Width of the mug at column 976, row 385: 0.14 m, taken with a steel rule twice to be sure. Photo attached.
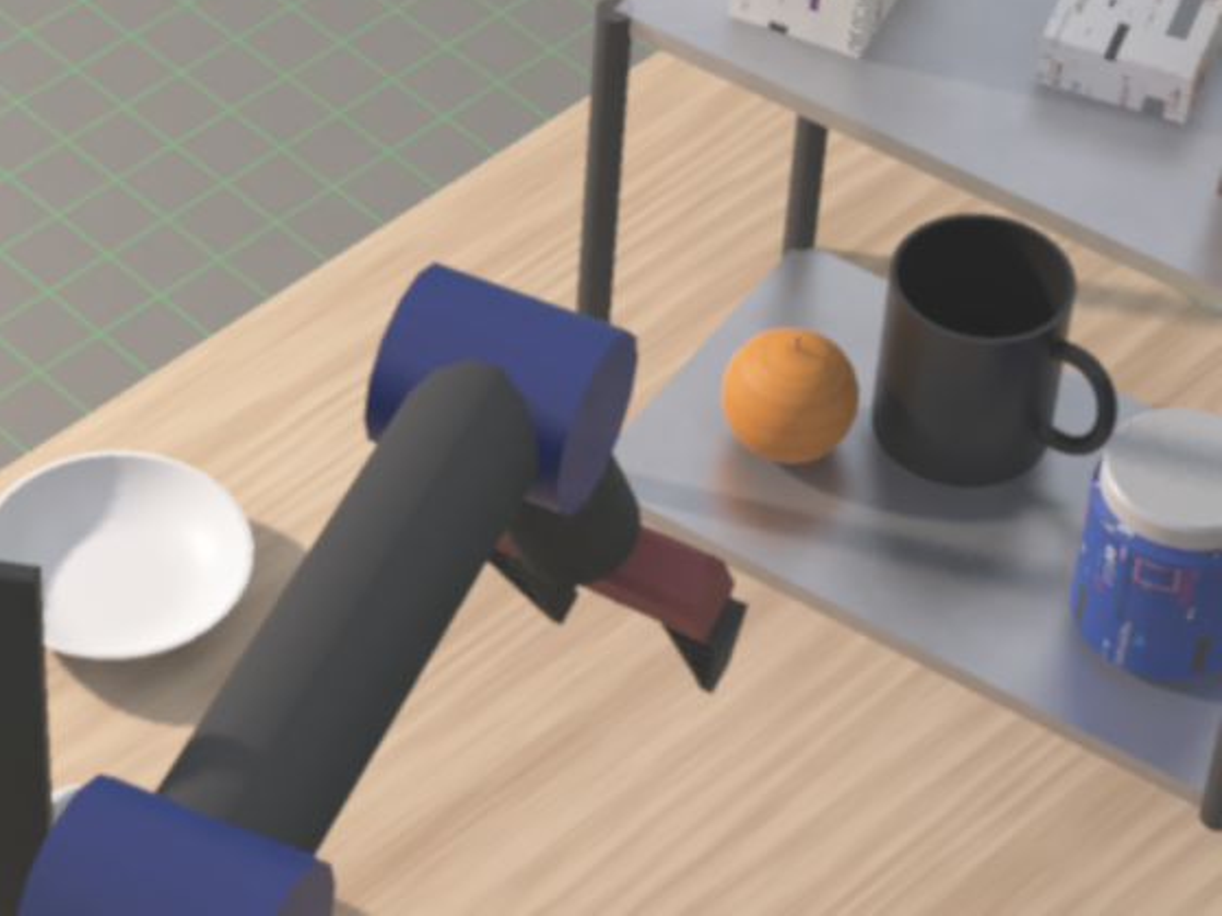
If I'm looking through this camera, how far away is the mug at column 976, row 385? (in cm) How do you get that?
Real span ≈ 14.0 cm (given)
Endpoints: (875, 381), (1070, 317)
Span in the image = sqrt((1070 - 875)^2 + (381 - 317)^2) = 205 px
Focal length ≈ 4630 px
Distance from the camera = focal length * real span / span in the image = 4630 * 14.0 / 205 = 316.2 cm
